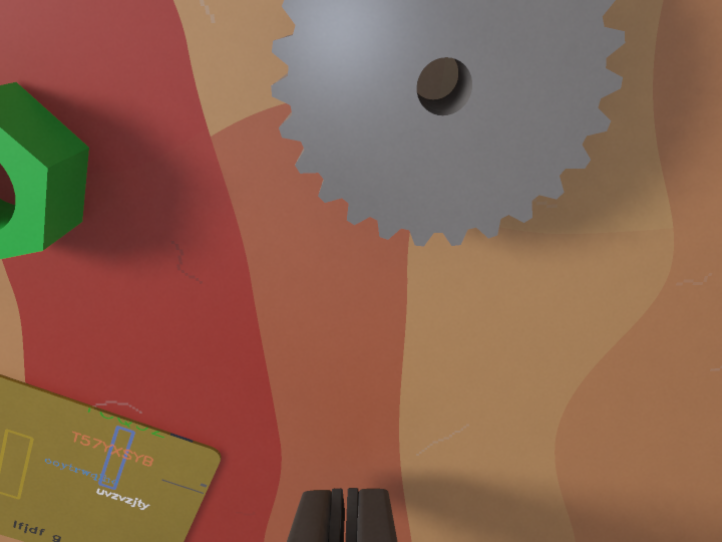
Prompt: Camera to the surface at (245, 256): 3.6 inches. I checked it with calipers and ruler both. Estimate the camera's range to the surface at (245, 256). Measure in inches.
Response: 3.6

